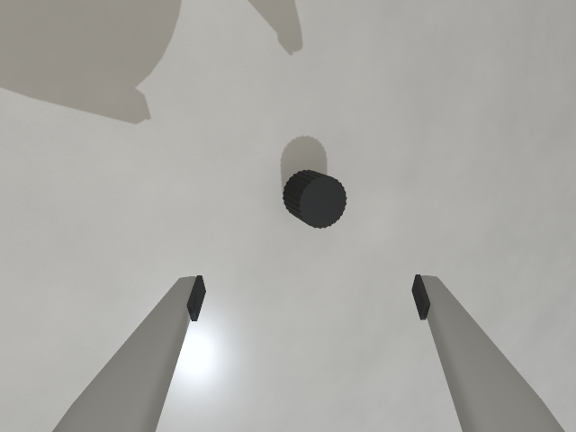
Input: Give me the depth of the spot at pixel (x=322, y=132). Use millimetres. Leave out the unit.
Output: 216
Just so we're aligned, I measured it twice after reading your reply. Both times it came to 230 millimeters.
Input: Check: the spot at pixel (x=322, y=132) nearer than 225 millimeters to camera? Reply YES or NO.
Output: NO
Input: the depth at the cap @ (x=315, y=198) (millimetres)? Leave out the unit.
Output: 211
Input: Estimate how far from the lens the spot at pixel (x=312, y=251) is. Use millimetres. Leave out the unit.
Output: 251
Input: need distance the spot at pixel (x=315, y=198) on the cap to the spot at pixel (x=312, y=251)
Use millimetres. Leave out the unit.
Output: 53
